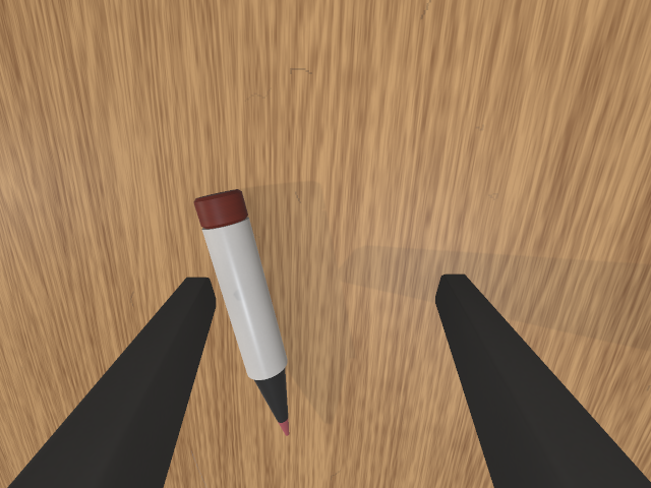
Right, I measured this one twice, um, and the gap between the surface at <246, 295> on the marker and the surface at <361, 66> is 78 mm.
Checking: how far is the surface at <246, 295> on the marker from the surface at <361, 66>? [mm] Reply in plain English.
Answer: A string stretched from the surface at <246, 295> on the marker to the surface at <361, 66> would measure 78 mm.
